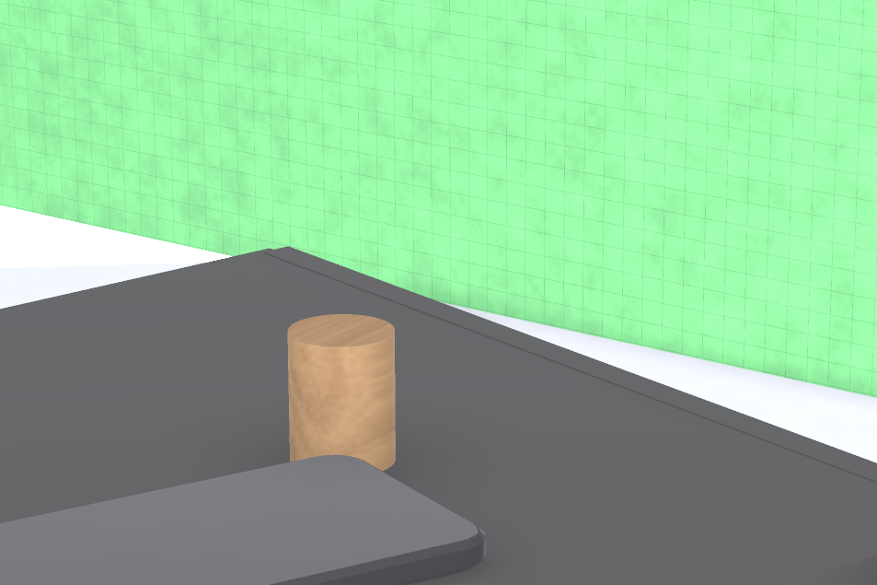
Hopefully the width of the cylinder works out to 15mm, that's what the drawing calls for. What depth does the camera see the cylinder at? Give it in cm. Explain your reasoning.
True size ~ 2.8 cm
Edges: (289, 392), (394, 392)
Size in the image = 394 - 289 = 105 px
Focal length ~ 3430 px
Distance from the camera = focal length * true size / size in the image = 3430 * 2.8 / 105 = 91.5 cm
